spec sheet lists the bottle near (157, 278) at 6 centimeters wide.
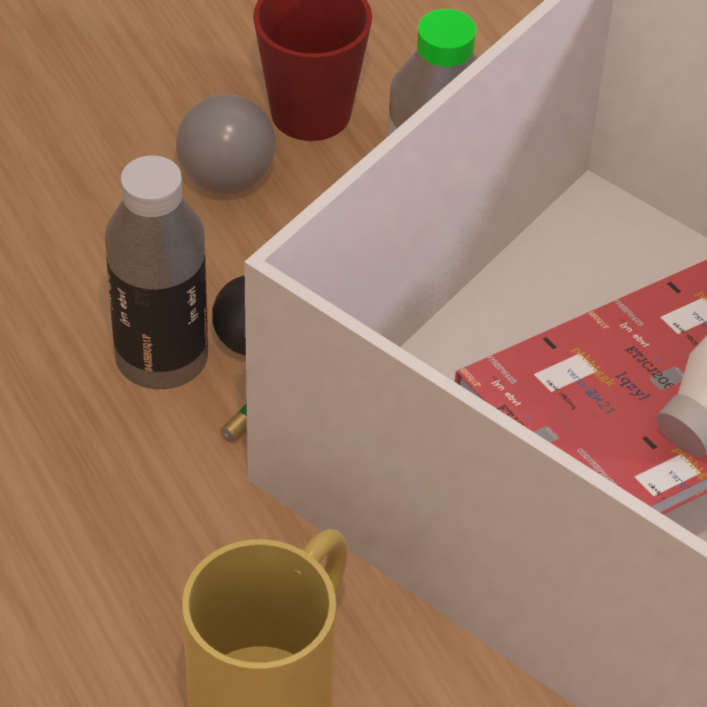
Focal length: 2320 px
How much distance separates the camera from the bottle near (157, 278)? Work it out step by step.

Real size ≈ 6.0 cm, as given
Opposite edges: (107, 274), (204, 270)
Size in pixels = √((204 − 107)² + (274 − 270)²) = 97 px
Depth = focal length × real size ÷ size in pixels = 2320 × 6.0 ÷ 97 = 143.5 cm
